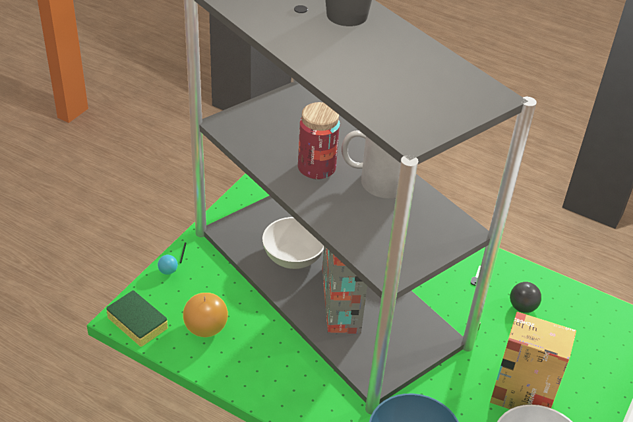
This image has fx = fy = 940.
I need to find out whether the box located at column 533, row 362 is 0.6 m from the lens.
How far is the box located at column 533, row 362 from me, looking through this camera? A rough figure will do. Approximately 1.5 m.
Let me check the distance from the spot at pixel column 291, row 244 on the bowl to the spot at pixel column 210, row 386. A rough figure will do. Looks like 0.3 m.
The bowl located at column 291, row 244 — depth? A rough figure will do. 1.8 m from the camera.
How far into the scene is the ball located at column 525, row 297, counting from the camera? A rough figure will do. Roughly 1.7 m from the viewpoint.
